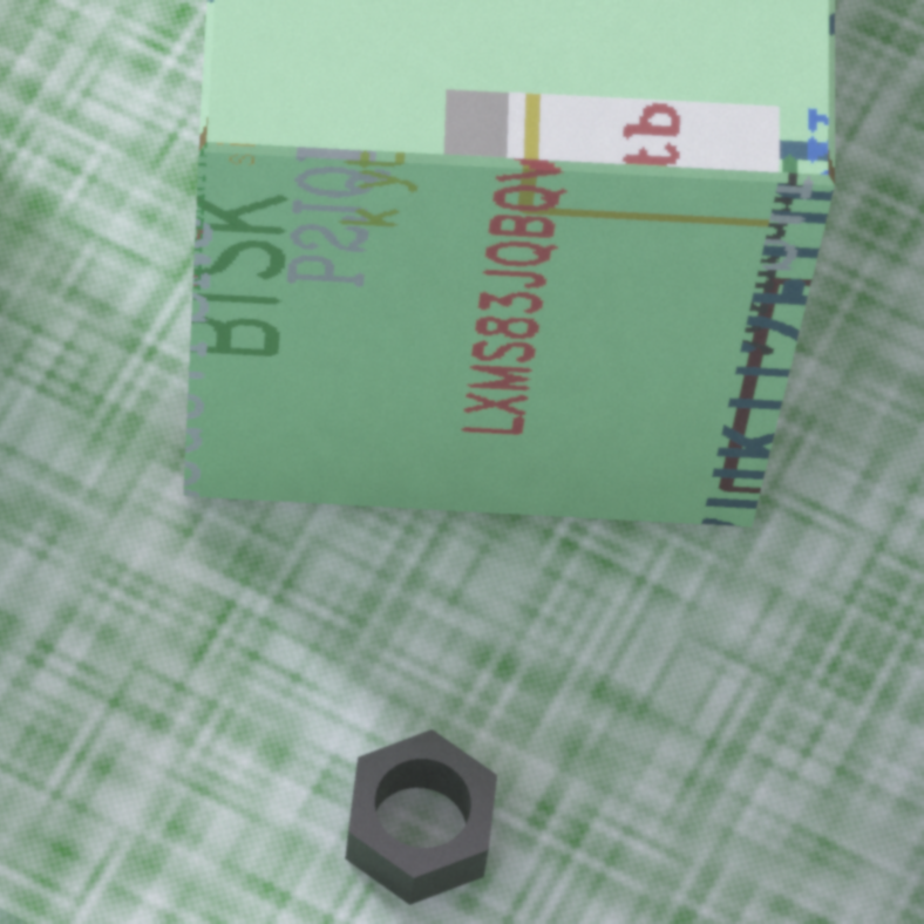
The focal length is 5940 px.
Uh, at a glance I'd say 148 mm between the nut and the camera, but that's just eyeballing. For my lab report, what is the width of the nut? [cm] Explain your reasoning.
Distance from the camera: about 67.2 cm
Endpoints: (350, 808), (490, 825)
Apparent span = sqrt((490 - 350)^2 + (825 - 808)^2) = 141 px
Actual span = distance from the camera * apparent span / focal length = 67.2 * 141 / 5940 = 1.6 cm
